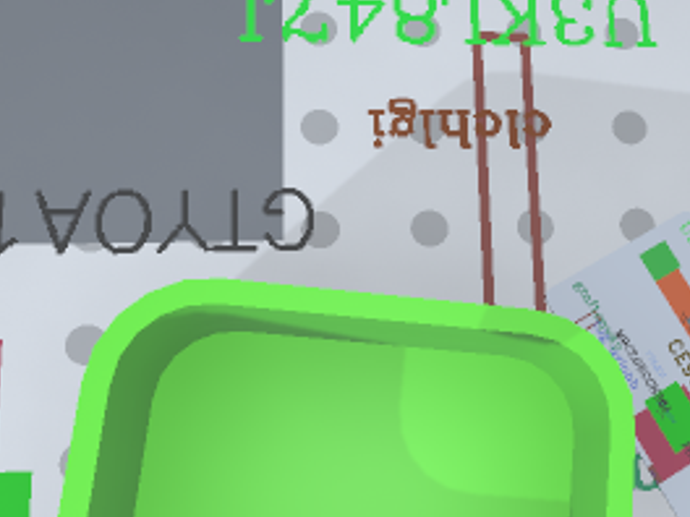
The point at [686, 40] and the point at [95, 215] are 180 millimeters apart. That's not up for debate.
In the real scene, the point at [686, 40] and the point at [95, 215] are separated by 180 millimeters, point to point.
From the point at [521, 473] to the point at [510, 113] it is 104 millimeters.
